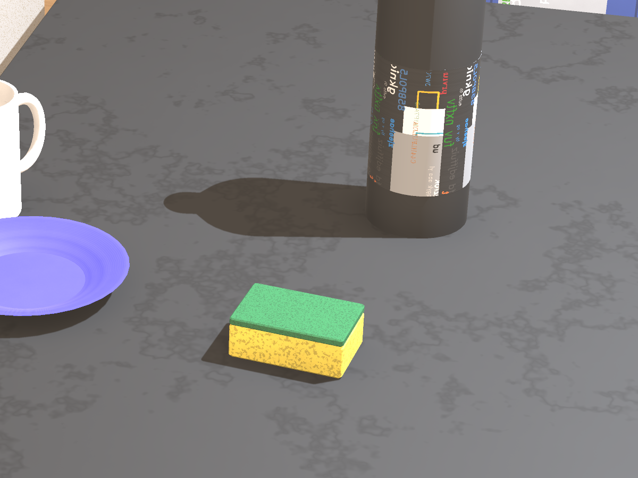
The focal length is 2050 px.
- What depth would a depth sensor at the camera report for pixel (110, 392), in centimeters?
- 150 centimeters
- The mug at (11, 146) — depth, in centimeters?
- 170 centimeters
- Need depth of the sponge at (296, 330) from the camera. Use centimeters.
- 152 centimeters
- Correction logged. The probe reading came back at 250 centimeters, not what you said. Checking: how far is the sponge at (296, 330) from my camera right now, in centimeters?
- 250 centimeters
